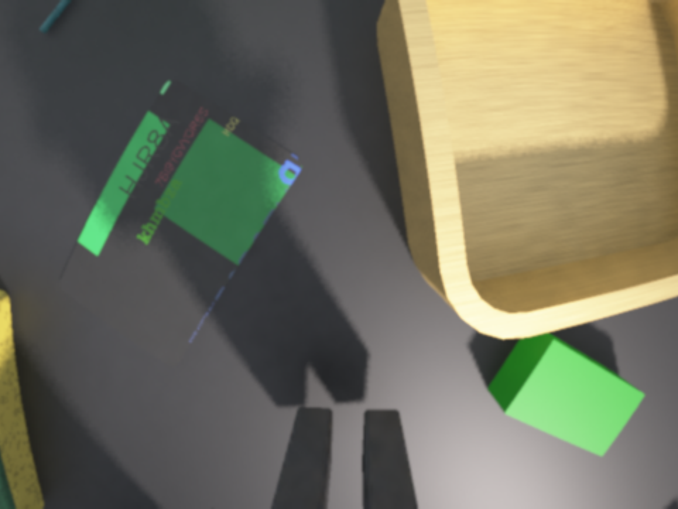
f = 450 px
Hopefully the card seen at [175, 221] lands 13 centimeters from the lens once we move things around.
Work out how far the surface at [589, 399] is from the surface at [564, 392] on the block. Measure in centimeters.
Around 1.3 centimeters.
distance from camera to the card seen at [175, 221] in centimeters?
Around 14.3 centimeters.
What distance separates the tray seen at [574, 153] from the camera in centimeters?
Around 14.3 centimeters.
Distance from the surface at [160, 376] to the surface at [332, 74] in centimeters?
Around 12.2 centimeters.
